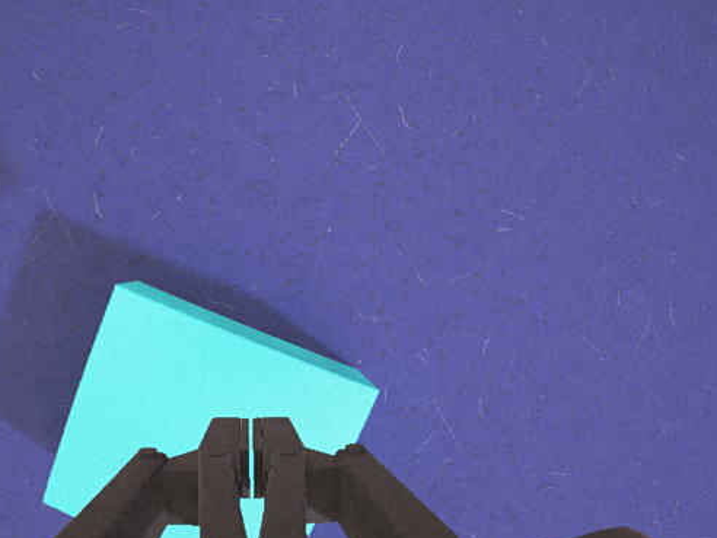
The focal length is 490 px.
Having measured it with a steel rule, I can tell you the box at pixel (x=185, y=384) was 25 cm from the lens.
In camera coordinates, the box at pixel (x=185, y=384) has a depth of 25 cm.
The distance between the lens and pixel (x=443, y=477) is 35.1 cm.
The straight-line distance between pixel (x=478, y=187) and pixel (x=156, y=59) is 24.7 cm.
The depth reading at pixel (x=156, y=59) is 29.7 cm.
